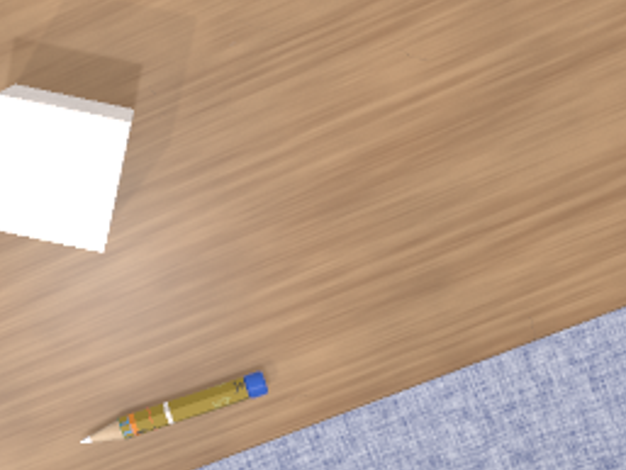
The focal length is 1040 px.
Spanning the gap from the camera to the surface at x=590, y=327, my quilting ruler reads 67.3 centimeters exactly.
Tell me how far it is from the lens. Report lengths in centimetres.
67.3 centimeters
